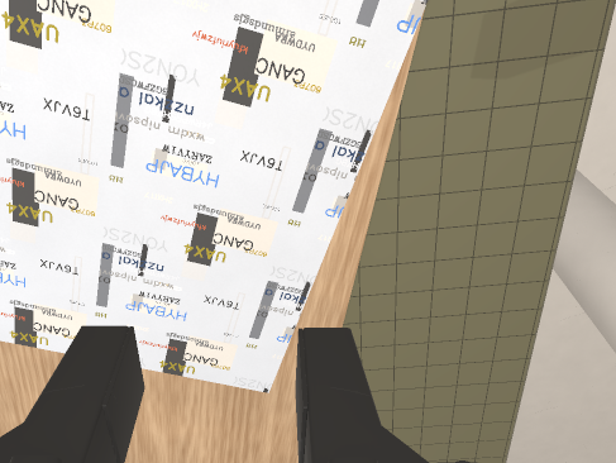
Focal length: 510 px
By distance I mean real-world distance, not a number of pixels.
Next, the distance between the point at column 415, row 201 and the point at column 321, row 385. about 5 inches
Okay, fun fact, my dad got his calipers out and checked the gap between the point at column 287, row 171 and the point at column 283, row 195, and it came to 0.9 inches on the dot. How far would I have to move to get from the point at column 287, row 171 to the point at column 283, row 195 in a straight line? 0.9 inches
